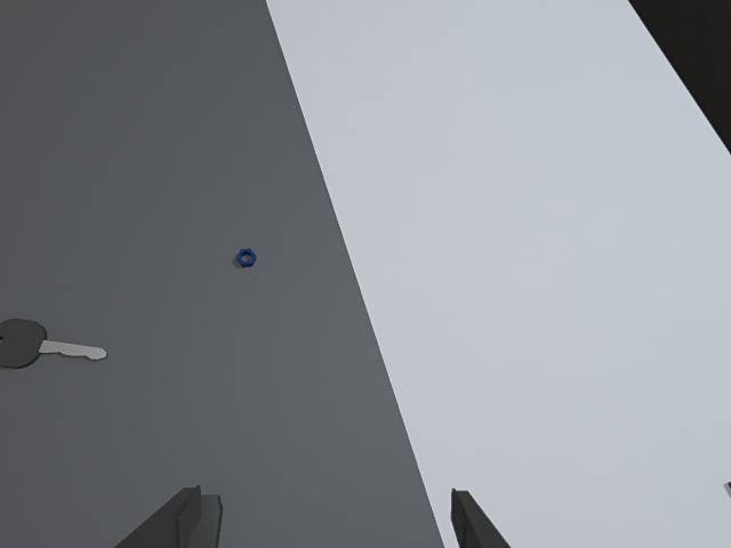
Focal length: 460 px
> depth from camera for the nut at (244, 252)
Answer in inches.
10.5
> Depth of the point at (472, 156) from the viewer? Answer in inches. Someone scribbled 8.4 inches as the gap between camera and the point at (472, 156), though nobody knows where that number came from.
13
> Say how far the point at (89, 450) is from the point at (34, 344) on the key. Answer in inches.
2.4
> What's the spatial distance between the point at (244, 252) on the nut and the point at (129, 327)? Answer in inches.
2.9
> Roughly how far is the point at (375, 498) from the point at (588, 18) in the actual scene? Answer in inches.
17.4
